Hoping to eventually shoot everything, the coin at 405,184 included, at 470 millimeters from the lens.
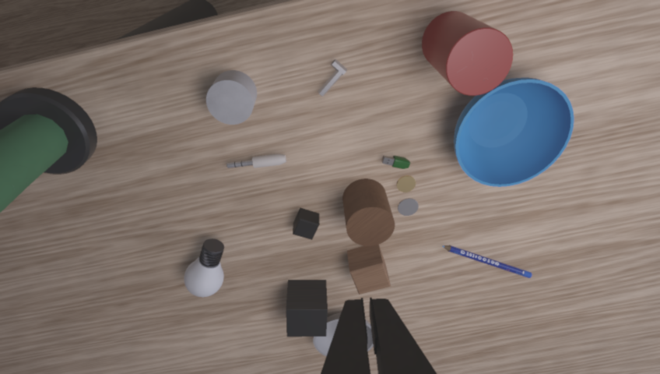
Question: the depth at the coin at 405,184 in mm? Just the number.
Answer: 475

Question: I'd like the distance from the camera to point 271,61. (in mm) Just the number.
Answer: 395

